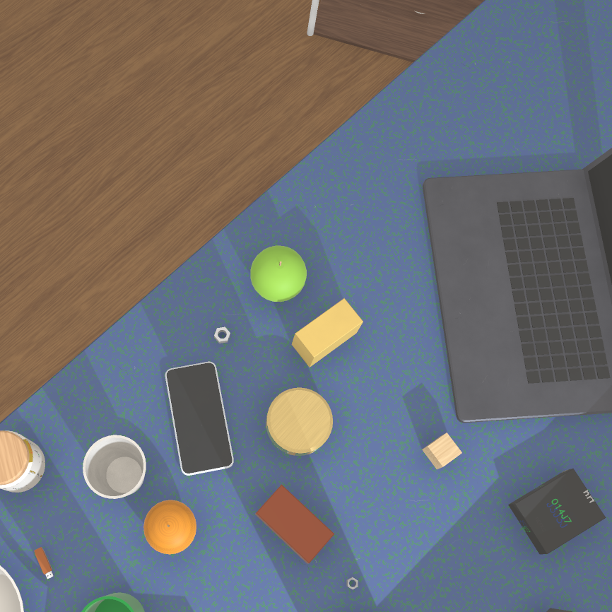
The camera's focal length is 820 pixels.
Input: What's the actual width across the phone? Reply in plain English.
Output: The phone has a width of 69 mm.
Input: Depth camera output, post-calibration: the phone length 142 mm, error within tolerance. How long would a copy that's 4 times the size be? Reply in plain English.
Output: It works out to 568 mm.
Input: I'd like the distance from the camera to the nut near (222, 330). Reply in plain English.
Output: The depth of the nut near (222, 330) is 1109 mm.
